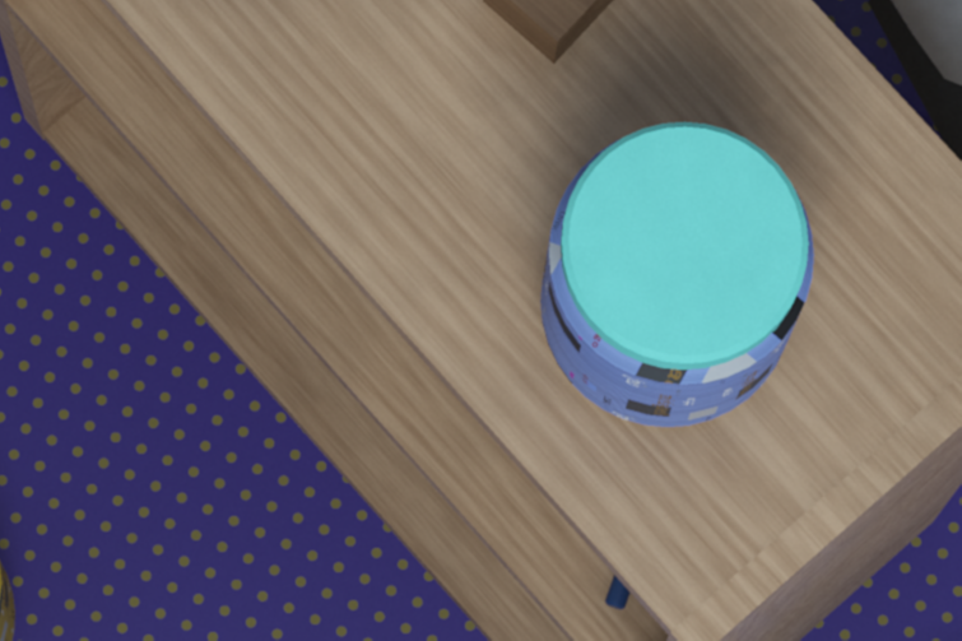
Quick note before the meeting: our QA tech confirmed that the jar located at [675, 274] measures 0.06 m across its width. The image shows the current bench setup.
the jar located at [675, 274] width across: 0.06 m
